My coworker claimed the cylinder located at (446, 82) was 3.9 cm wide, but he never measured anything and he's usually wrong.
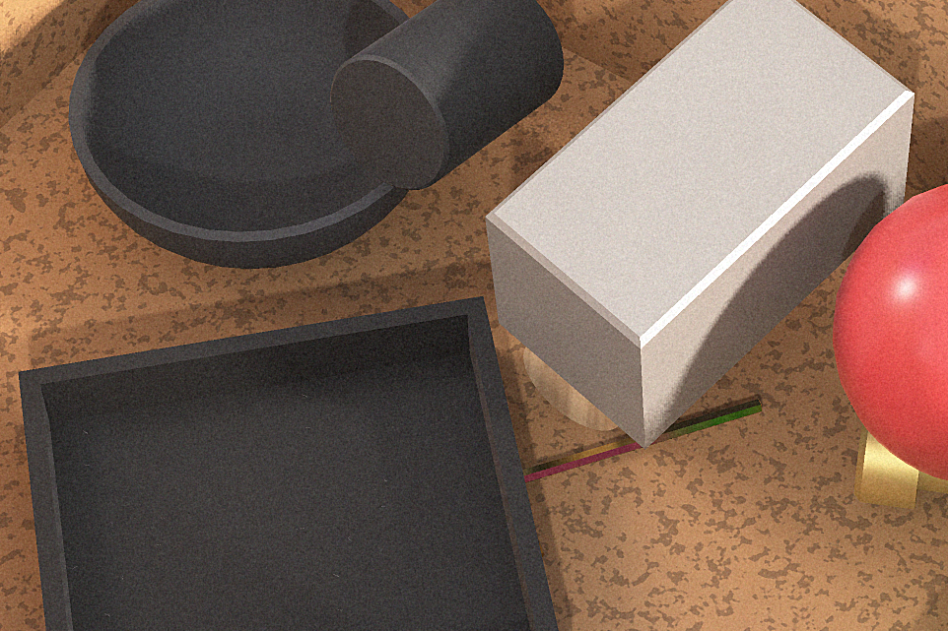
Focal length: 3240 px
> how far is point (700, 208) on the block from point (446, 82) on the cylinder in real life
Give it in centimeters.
7.7 cm.
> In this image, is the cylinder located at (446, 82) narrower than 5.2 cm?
Yes.
